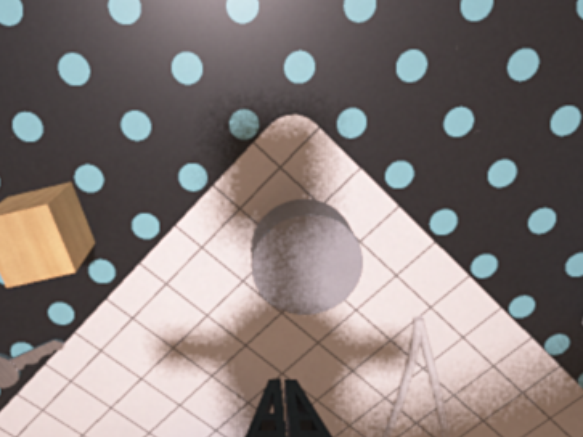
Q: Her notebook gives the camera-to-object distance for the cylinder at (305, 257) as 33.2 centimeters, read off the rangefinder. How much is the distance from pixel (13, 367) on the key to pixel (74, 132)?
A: 19.6 centimeters
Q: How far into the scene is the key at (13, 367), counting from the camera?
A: 37.4 centimeters
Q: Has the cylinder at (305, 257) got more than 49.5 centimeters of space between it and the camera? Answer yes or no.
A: no
